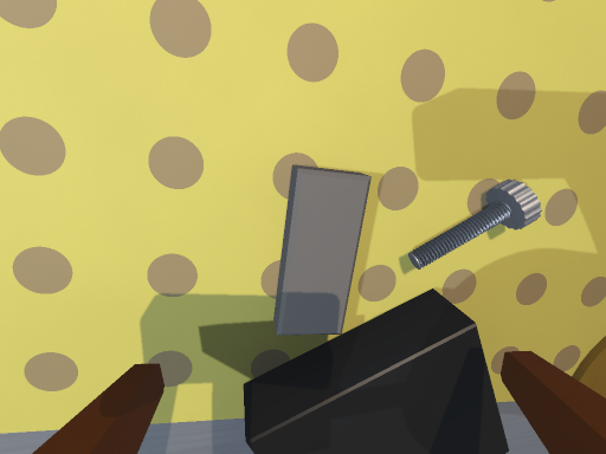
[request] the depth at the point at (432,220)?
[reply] About 13.3 cm from the camera.
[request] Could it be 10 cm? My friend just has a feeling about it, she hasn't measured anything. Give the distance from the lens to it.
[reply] It's about 13.3 cm away.
